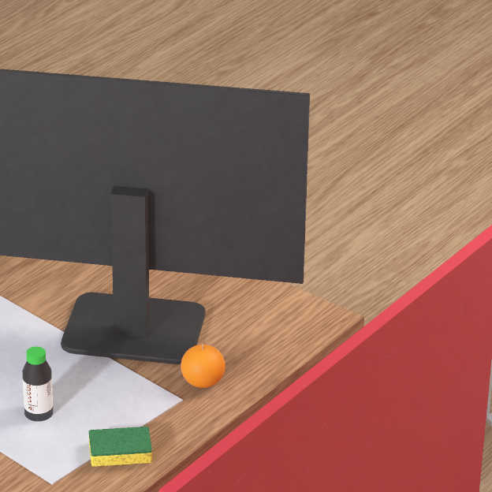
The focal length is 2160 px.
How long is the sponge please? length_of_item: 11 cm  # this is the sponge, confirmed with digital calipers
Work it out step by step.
True span = 11.0 cm (from the question)
So the length is 11.0 cm.
